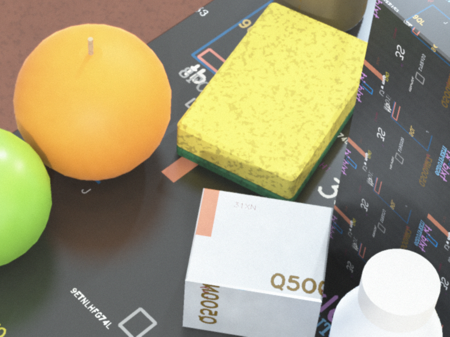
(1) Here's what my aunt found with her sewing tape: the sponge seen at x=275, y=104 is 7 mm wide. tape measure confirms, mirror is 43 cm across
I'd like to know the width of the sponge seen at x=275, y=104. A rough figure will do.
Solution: 7 mm can't be right. It looks like about 7 cm.
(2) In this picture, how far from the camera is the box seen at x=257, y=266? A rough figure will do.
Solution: About 60 cm from the camera.
